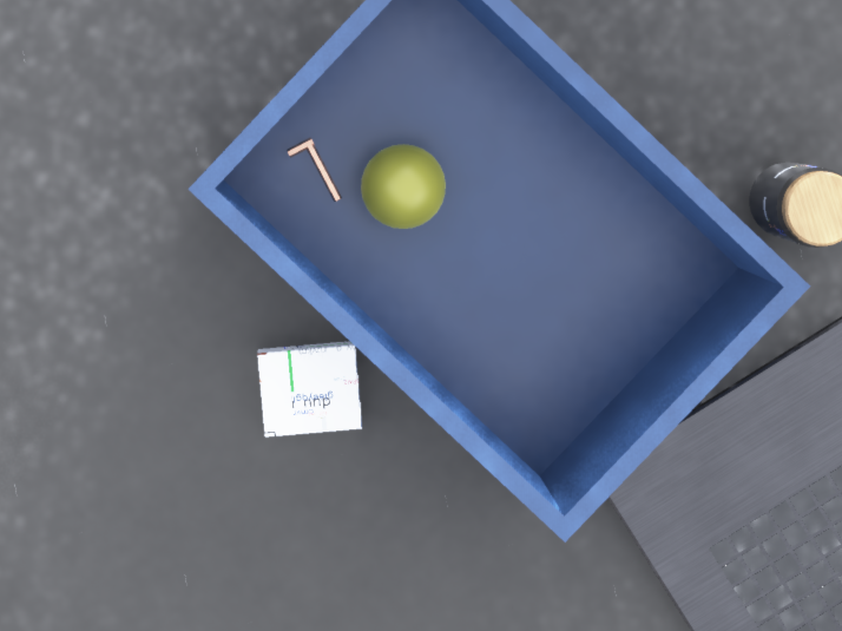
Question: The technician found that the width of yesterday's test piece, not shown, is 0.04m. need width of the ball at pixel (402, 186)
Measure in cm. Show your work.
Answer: Depth ≈ 174.9 cm
Edge pixels: (361, 186), (445, 186)
Size in the image = 445 - 361 = 84 px
Focal length ≈ 2250 px
True size = depth × size in the image / focal length = 174.9 × 84 / 2250 = 6.5 cm
